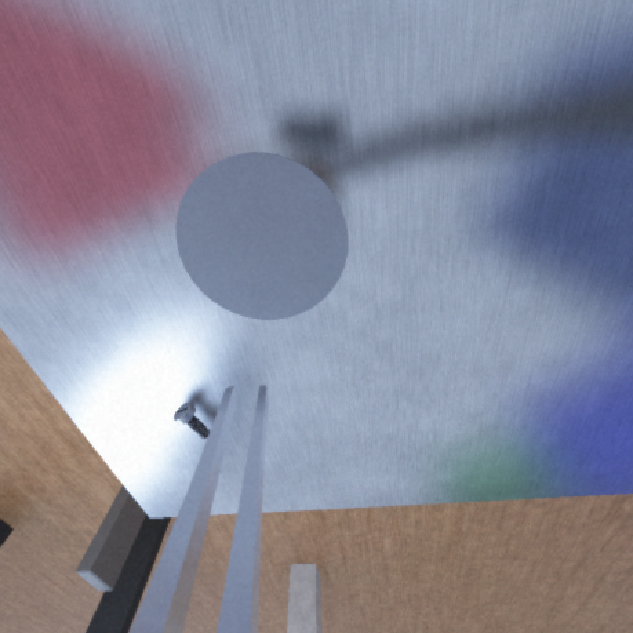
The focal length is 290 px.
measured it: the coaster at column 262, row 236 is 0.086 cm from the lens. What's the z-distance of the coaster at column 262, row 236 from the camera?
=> 0.086 cm can't be right. It looks like about 14.6 cm.
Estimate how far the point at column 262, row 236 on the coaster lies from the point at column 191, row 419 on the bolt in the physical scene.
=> Approximately 15 cm.
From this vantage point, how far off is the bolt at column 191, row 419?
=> Approximately 21.5 cm.
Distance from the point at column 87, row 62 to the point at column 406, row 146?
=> Approximately 14.2 cm.
